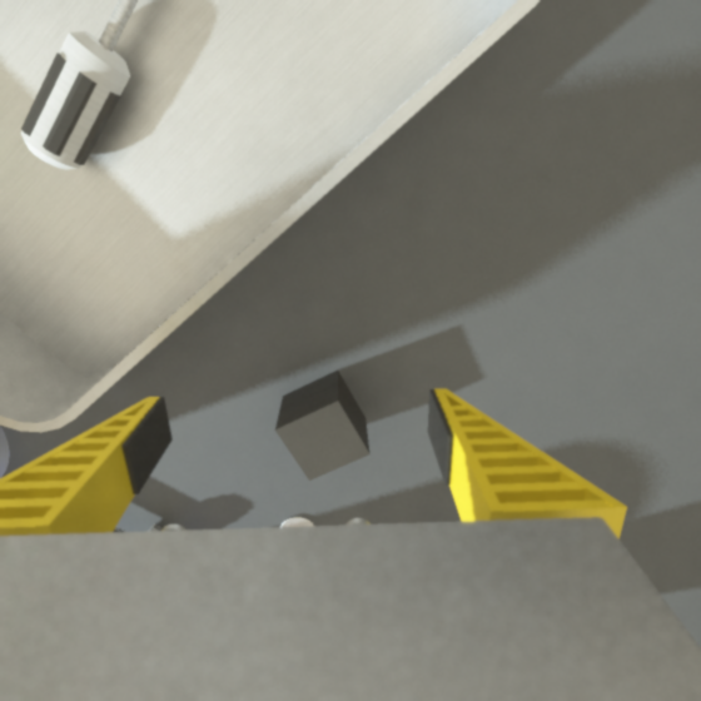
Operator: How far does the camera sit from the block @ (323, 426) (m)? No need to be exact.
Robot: 0.19
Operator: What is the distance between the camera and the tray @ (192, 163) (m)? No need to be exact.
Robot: 0.17
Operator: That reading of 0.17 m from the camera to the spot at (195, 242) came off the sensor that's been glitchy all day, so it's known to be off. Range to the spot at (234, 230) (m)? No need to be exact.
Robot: 0.18
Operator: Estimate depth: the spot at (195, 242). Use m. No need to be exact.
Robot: 0.19
